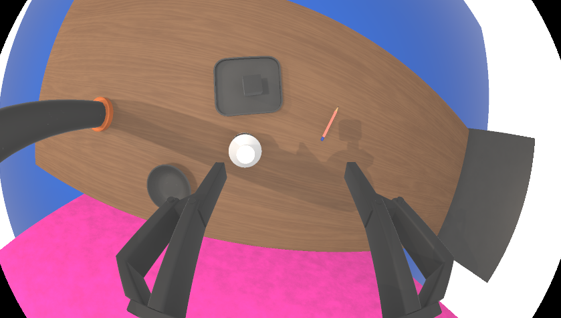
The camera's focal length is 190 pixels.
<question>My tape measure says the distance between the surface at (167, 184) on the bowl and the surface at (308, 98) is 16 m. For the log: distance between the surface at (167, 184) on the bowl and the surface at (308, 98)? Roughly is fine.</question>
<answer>That 16 m doesn't fit this picture. I'd estimate 16 inches.</answer>
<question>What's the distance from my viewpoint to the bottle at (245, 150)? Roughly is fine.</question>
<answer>12 inches</answer>
